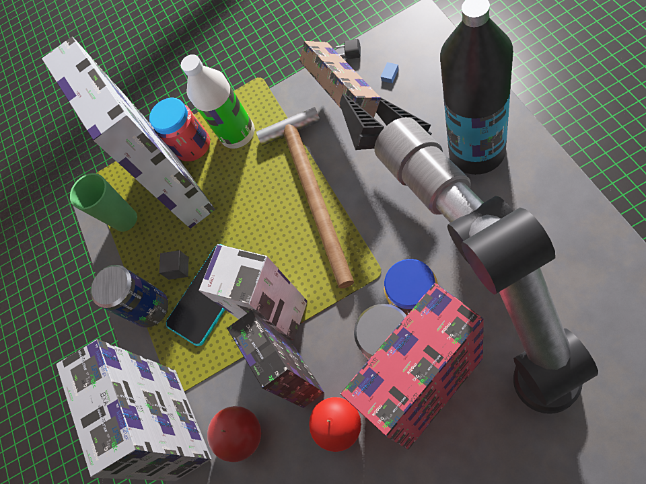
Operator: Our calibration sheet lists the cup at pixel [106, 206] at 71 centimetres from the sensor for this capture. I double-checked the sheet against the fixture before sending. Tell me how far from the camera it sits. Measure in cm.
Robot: 71 centimetres
